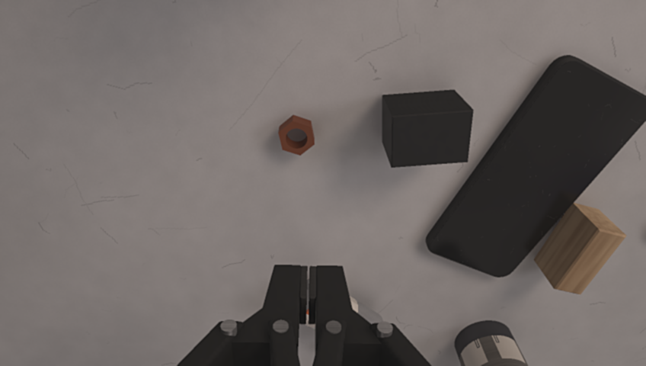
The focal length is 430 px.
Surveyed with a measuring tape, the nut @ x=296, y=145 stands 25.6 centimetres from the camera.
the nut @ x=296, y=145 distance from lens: 25.6 centimetres
